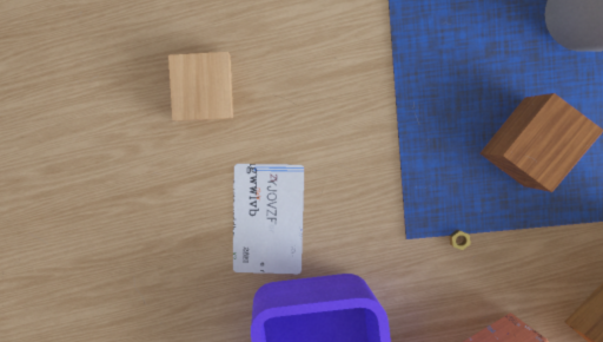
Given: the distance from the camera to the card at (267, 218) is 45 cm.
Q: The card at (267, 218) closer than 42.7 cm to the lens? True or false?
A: False.
